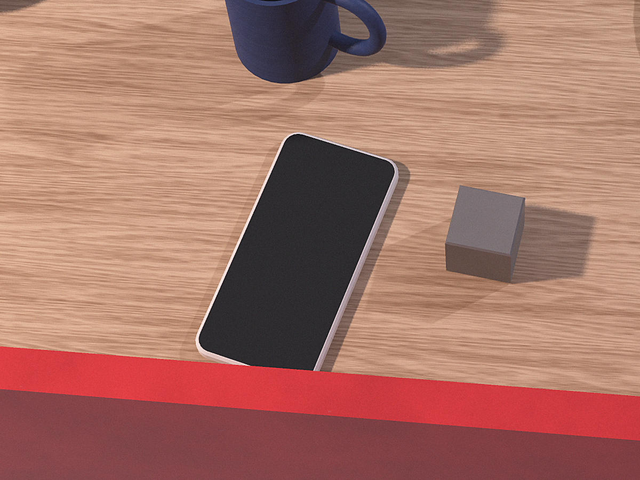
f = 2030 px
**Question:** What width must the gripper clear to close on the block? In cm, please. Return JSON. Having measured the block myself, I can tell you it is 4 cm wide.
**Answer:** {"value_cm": 4}

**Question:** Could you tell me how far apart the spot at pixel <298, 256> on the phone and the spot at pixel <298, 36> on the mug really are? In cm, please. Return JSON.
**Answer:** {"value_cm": 13}

